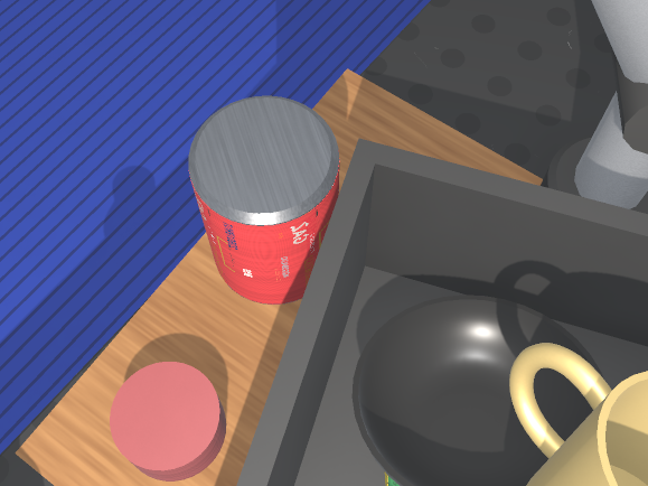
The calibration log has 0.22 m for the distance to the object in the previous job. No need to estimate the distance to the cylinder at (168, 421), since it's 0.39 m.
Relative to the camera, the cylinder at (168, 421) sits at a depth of 0.39 m.
